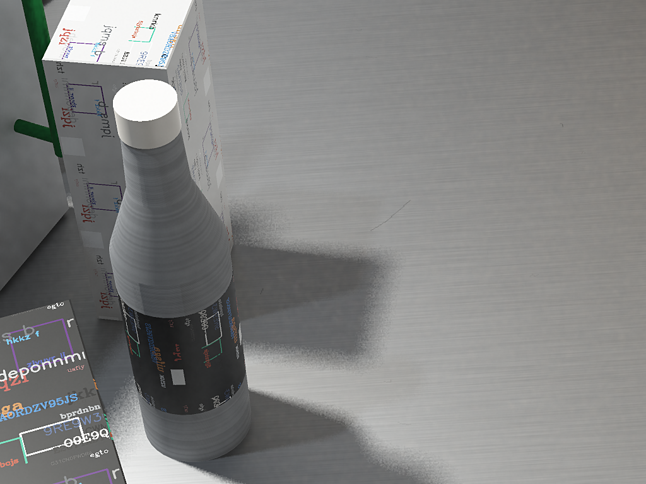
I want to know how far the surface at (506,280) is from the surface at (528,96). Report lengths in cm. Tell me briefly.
Estimated: 17.1 cm.

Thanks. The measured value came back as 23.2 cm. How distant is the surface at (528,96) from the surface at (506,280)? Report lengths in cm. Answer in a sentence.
I get 23.2 cm.

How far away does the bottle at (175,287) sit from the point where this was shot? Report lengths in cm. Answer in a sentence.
The depth is 115.9 cm.

